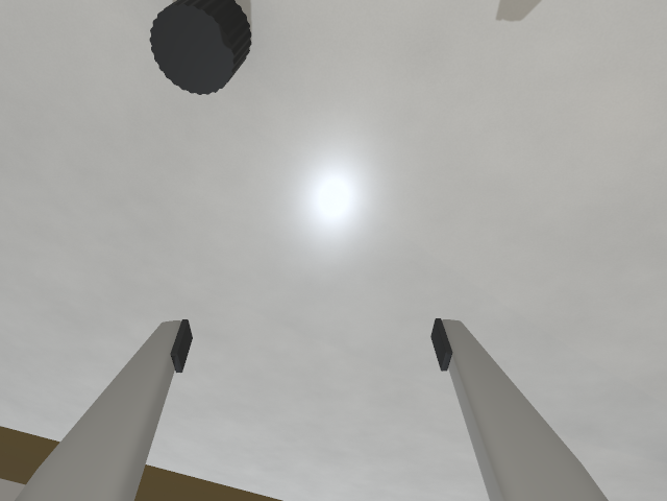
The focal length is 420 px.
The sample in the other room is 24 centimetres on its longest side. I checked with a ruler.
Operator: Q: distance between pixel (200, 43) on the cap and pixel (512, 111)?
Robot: About 12.3 centimetres
